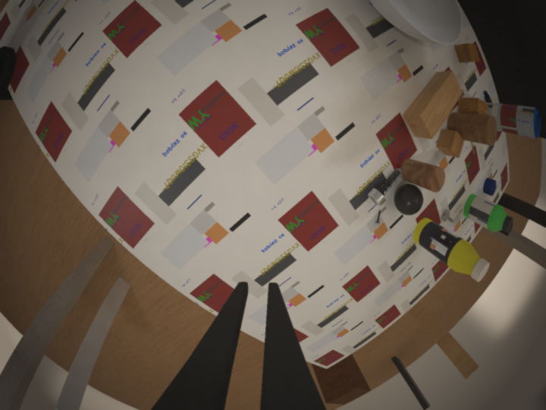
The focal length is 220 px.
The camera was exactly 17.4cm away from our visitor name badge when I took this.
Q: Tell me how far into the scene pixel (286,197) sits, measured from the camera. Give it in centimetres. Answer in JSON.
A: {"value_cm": 24.6}
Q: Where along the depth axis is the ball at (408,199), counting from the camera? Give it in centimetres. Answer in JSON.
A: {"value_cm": 23.7}
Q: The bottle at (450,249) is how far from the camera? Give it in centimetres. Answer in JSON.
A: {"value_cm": 22.9}
